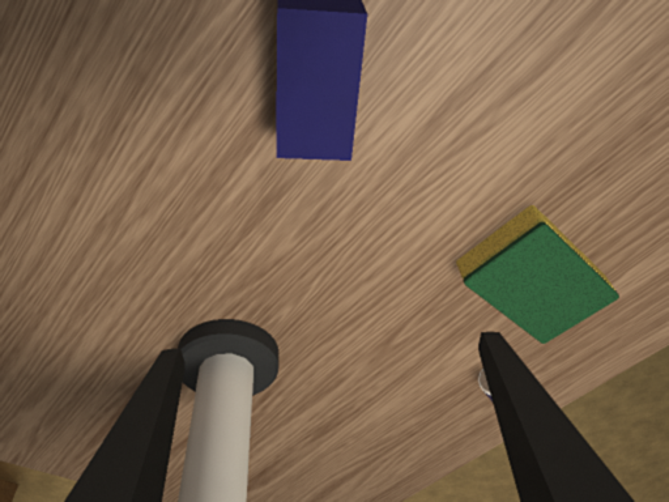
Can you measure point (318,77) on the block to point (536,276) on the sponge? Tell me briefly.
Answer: Looks like 23 cm.
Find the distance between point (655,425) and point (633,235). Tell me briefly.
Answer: Around 205.6 cm.
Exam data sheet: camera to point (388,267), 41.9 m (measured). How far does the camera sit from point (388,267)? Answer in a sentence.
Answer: 41.9 m can't be right. It looks like about 41.9 cm.
